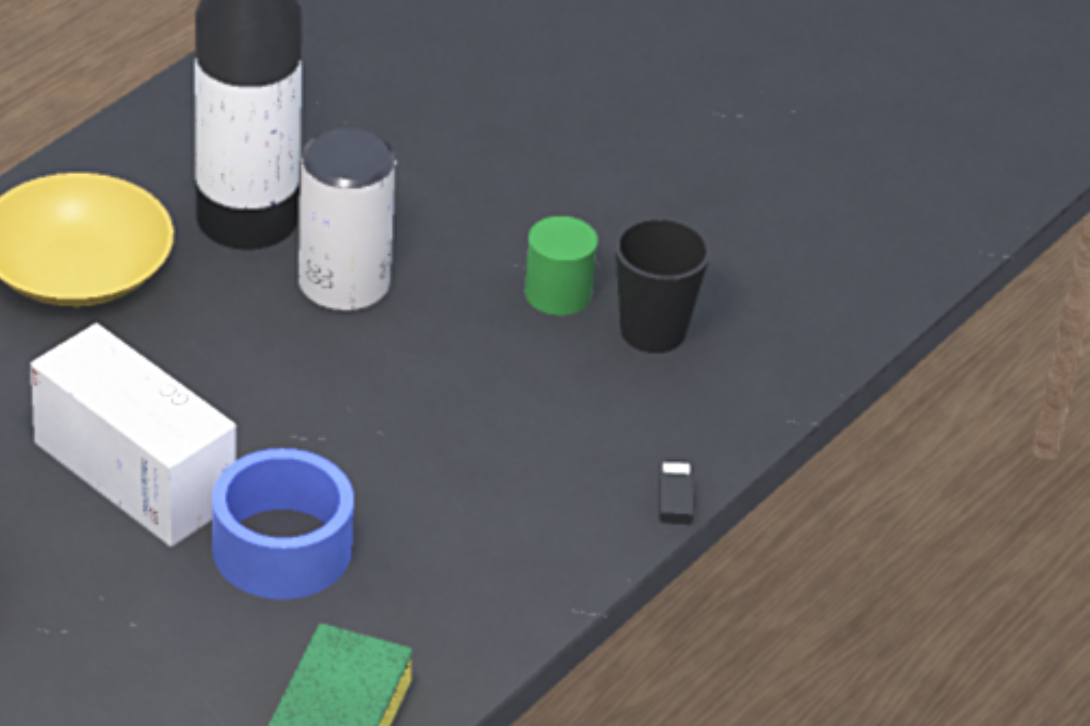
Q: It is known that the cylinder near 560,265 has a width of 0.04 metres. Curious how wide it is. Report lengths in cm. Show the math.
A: True span = 4.0 cm (as stated)
Answer: 4.0 cm
